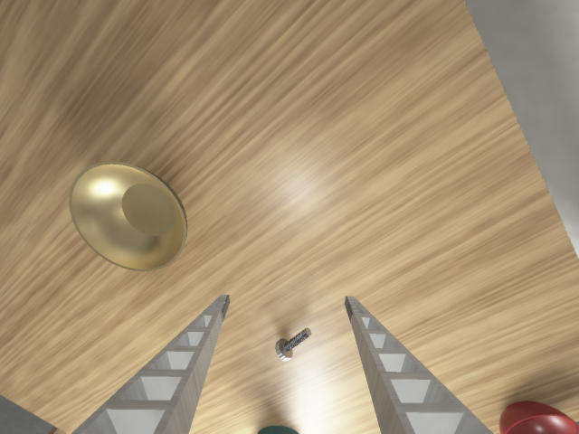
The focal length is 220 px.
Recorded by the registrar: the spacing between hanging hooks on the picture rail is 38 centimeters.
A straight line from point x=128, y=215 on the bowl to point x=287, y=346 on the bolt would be 27.6 centimeters long.
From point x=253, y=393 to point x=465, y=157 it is 47.4 centimeters.
